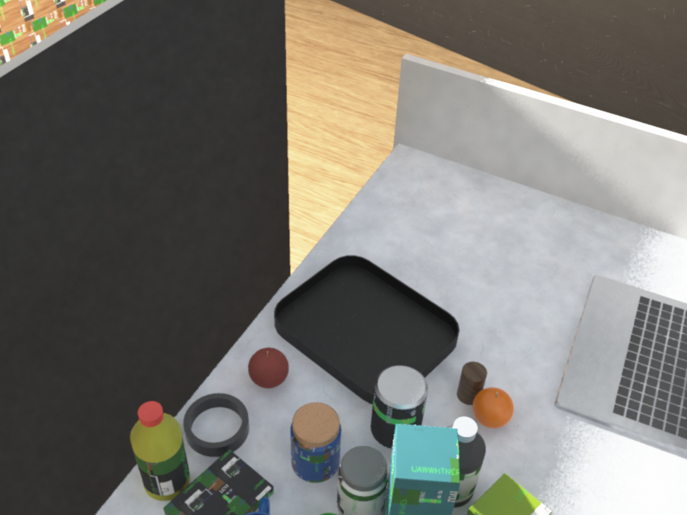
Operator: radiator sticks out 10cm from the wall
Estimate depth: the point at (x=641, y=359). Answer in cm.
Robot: 126
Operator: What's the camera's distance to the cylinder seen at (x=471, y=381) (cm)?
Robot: 116.2
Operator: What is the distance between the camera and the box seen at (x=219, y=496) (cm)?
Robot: 106
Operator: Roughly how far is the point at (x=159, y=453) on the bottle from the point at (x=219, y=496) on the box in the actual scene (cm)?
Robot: 11.9
